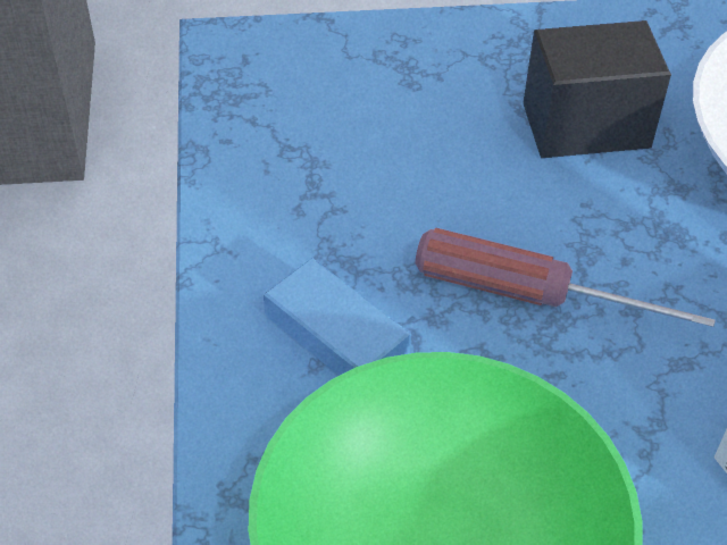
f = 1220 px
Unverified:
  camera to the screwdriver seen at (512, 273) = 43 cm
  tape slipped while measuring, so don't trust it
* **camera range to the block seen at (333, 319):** 54 cm
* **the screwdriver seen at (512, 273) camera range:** 55 cm
